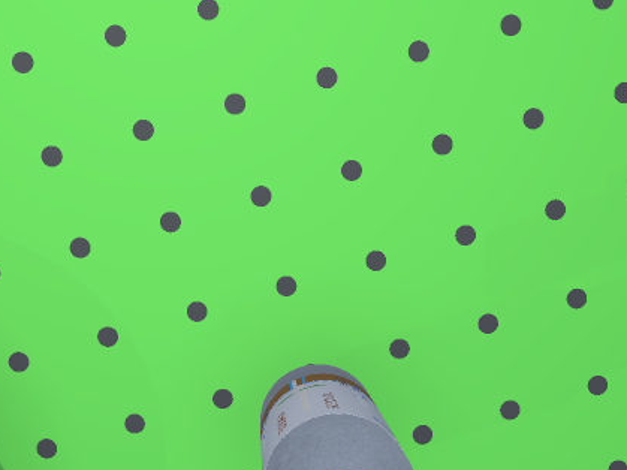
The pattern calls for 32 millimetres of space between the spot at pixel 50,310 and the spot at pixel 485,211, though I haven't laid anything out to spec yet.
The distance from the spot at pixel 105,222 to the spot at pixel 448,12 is 140 millimetres.
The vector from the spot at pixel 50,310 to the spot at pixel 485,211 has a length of 159 millimetres.
